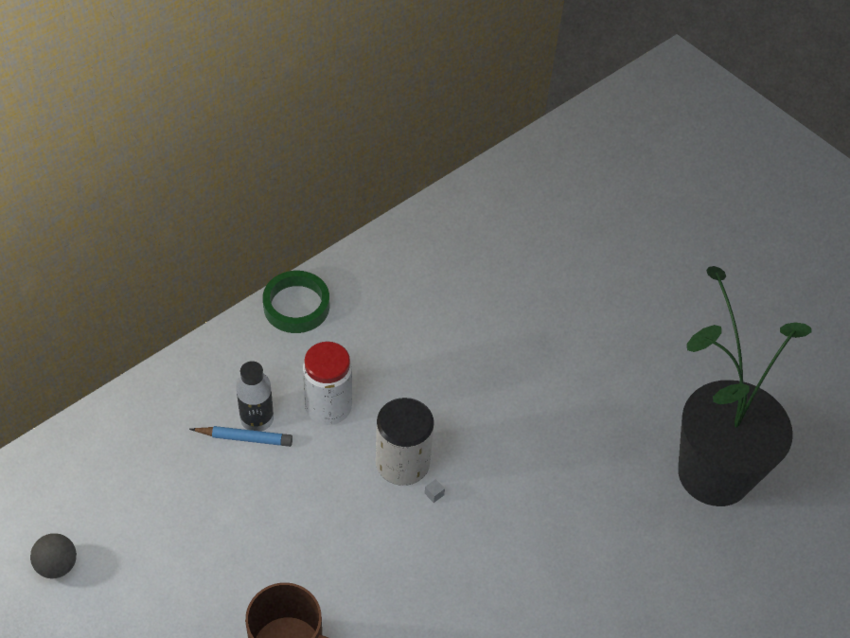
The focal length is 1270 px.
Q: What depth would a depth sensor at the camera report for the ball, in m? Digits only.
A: 1.58
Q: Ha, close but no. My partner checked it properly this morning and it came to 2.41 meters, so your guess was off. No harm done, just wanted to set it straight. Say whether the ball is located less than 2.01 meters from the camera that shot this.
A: no
